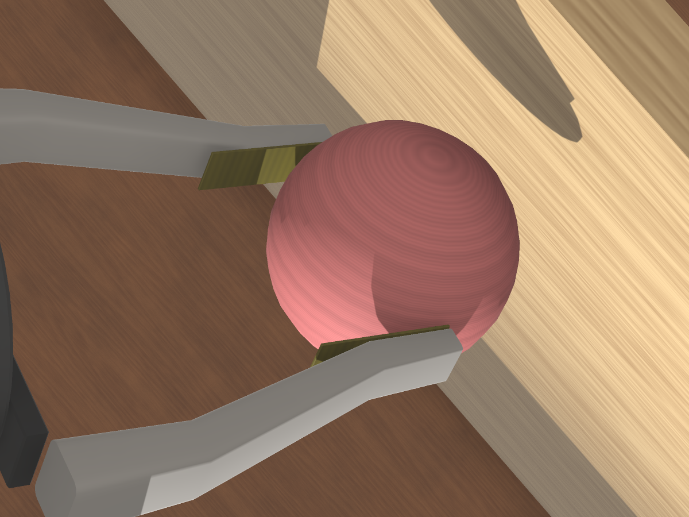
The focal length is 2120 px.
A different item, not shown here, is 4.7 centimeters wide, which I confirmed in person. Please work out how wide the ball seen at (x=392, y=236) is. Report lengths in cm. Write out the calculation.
Depth ≈ 55.0 cm
Edges: (267, 232), (519, 239)
Apparent size = √((519 - 267)² + (239 - 232)²) = 252 px
Real size = depth · apparent size / focal length = 55.0 · 252 / 2120 = 6.5 cm
